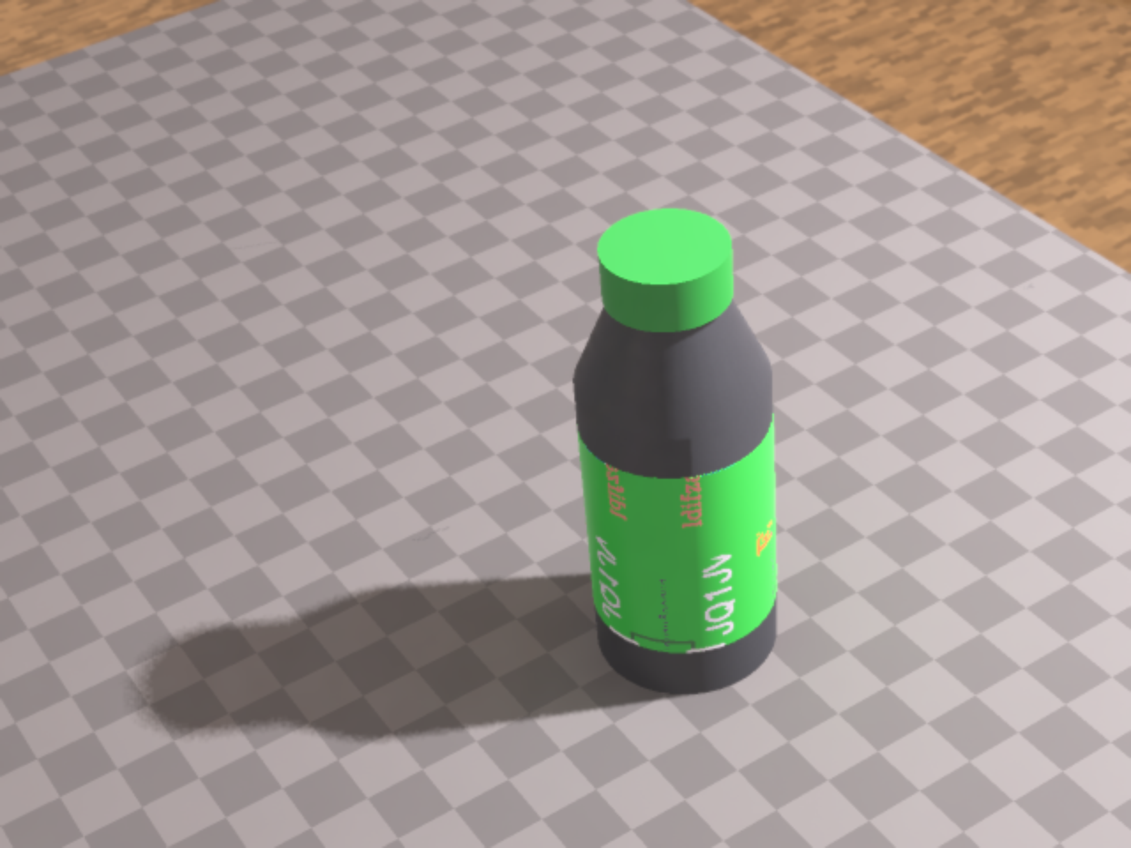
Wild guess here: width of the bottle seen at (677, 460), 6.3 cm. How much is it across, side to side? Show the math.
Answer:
Depth ≈ 48.4 cm
Edge pixels: (579, 455), (772, 447)
Size in pixels = √((772 − 579)² + (455 − 447)²) = 193 px
Focal length ≈ 2060 px
True size = depth × size in pixels ÷ focal length = 48.4 × 193 ÷ 2060 = 4.5 cm
